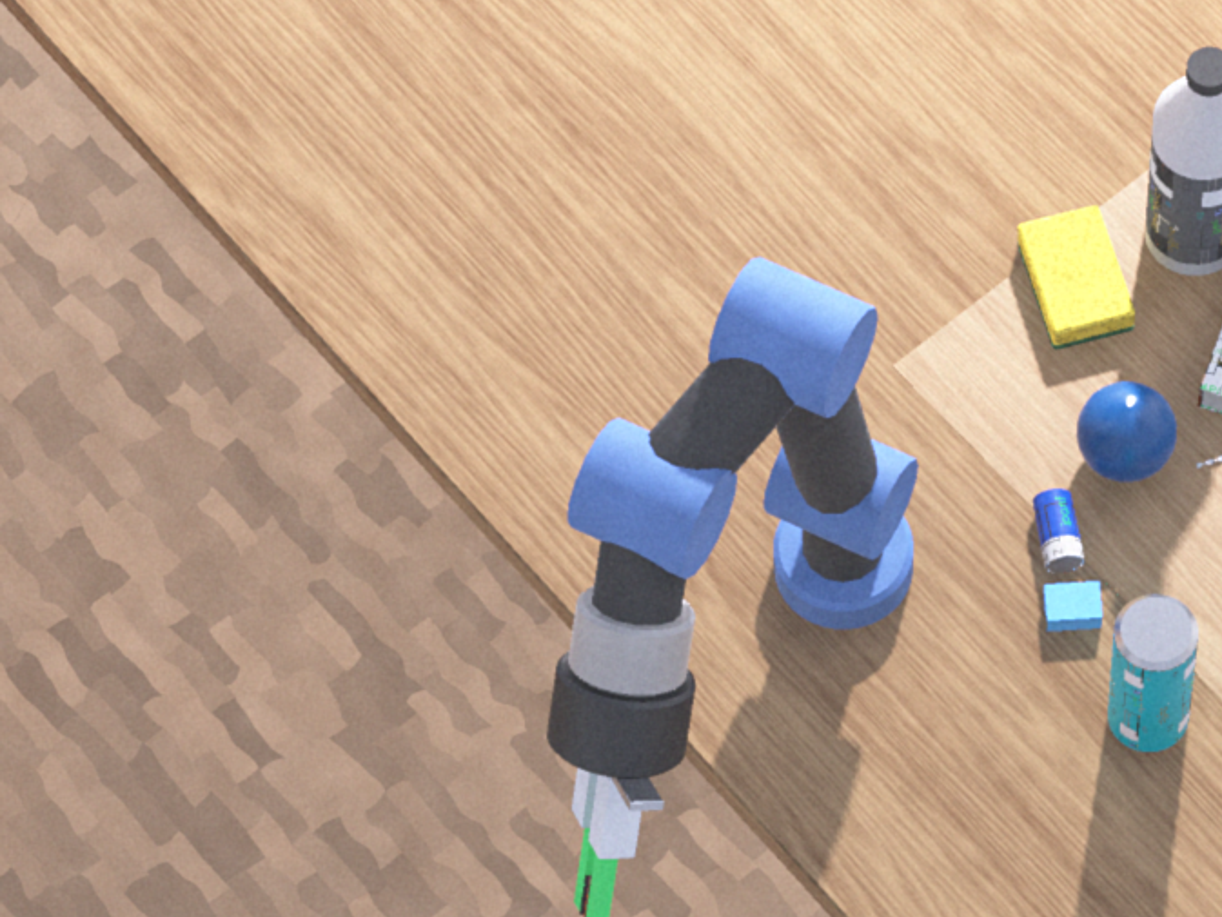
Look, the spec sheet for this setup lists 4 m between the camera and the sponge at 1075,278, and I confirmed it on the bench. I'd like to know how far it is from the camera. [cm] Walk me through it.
Distance ≈ 400.0 cm, as given
No estimate is needed, so the answer is 400.0 cm.
